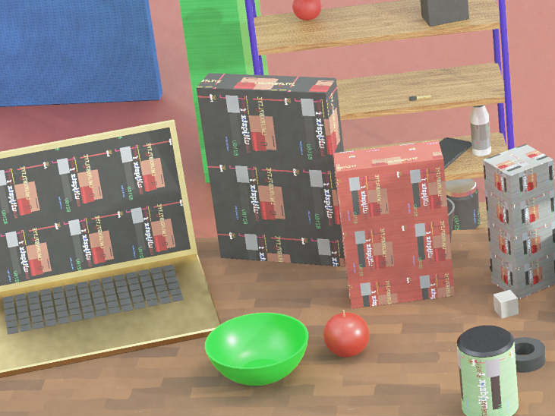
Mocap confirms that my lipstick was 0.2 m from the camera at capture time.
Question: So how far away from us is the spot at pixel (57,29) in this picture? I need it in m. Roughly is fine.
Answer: 5.4 m

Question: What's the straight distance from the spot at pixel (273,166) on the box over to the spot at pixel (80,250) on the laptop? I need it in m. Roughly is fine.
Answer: 0.3 m

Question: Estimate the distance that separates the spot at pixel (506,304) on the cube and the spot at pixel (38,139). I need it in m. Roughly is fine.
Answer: 2.7 m

